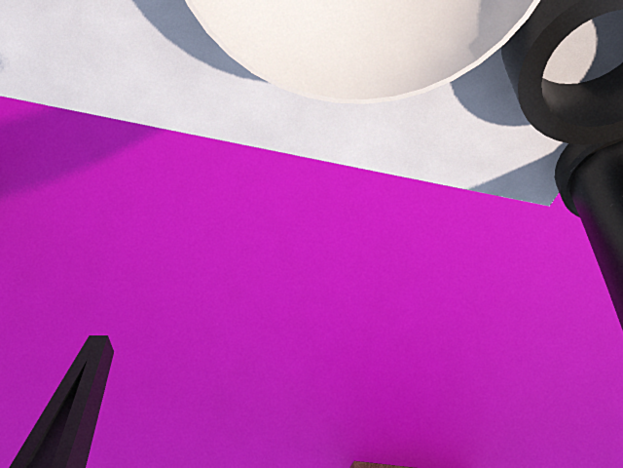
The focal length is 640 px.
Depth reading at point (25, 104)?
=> 1.44 m.
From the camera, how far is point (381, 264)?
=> 1.82 m.
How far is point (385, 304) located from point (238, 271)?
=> 0.47 m.
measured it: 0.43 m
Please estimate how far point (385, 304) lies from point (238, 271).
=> 0.43 m.
